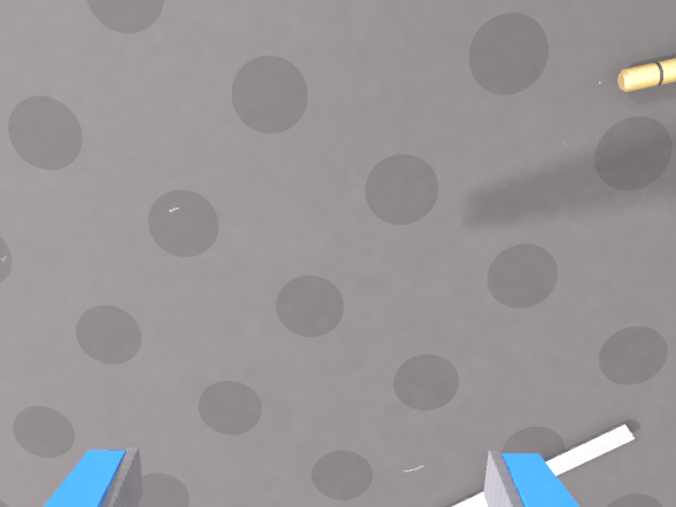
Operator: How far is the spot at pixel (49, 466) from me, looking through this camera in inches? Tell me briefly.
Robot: It's roughly 8.8 inches from the lens.
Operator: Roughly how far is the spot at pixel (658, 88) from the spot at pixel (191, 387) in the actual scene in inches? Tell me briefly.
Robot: ~7 inches
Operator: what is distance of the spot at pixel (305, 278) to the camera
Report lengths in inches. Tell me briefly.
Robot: I'd estimate 7.8 inches.
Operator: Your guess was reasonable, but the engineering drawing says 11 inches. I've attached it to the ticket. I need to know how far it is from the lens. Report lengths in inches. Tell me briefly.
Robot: The camera is 11 inches from the spot at pixel (305, 278).
